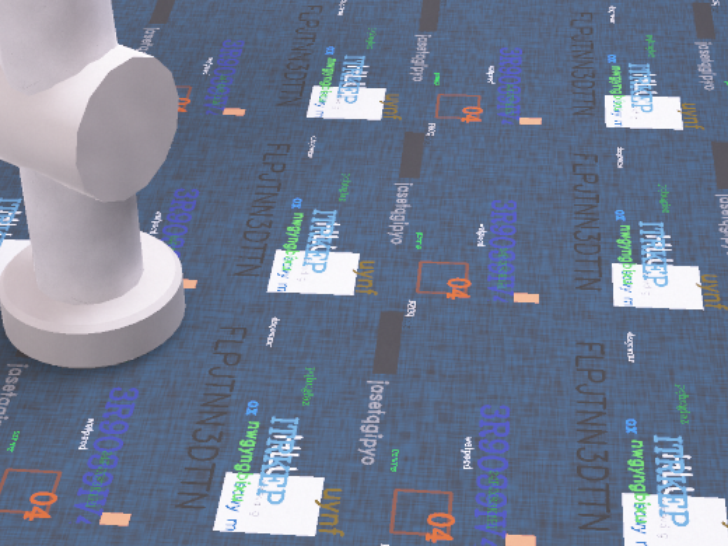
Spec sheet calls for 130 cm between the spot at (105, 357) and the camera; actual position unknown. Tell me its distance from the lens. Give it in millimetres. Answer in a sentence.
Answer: I'd estimate 1110 millimeters.
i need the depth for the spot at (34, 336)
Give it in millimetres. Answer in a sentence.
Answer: The spot at (34, 336) sits about 1109 millimeters away.
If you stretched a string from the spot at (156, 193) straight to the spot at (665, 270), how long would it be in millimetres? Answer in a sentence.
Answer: That's roughly 371 millimeters.
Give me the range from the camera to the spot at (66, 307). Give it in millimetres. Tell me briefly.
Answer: Approximately 1113 millimeters.
